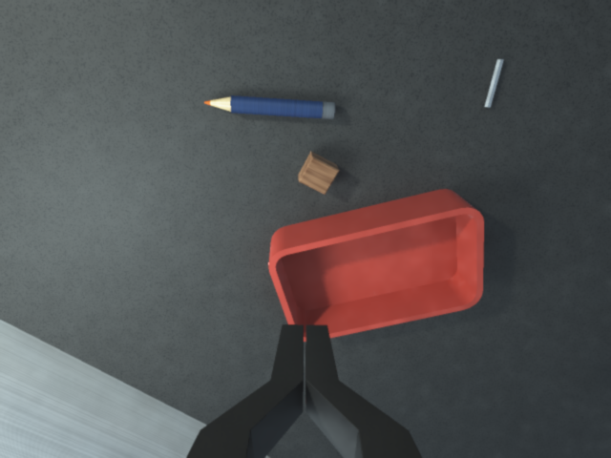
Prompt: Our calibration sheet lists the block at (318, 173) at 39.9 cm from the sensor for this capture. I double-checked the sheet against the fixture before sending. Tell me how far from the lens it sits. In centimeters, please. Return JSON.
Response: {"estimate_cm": 39.9}

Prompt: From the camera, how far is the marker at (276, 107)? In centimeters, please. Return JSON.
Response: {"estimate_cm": 37.1}

